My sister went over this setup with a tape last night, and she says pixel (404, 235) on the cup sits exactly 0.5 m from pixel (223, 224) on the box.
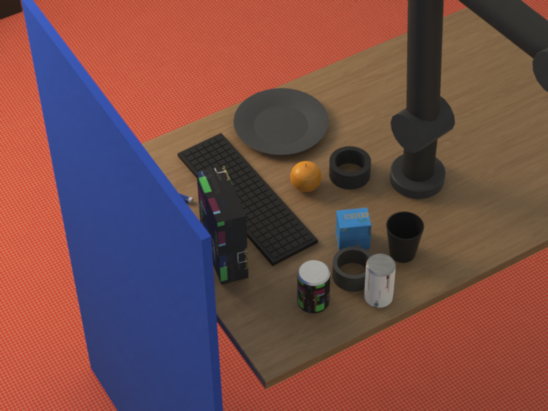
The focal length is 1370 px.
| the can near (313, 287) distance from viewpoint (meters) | 3.2 |
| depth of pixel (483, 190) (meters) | 3.6 |
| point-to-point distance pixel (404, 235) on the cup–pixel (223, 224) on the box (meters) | 0.5 |
